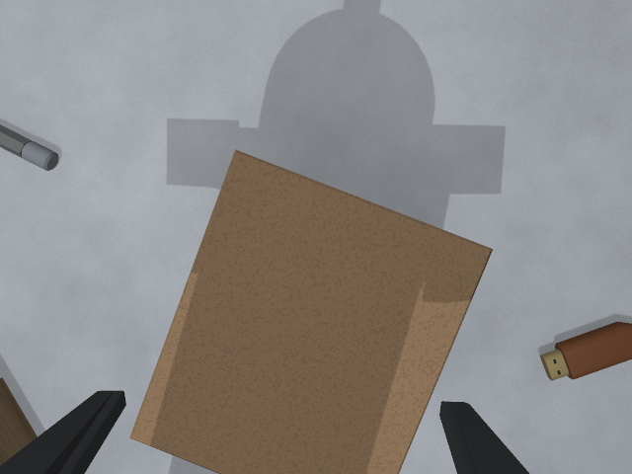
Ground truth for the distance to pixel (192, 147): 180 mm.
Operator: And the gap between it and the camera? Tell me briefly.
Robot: In camera coordinates, pixel (192, 147) has a depth of 180 mm.
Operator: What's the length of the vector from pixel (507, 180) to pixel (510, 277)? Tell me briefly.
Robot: Straight-line distance, pixel (507, 180) to pixel (510, 277): 36 mm.
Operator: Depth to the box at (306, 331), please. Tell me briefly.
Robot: Relative to the camera, the box at (306, 331) sits at a depth of 122 mm.
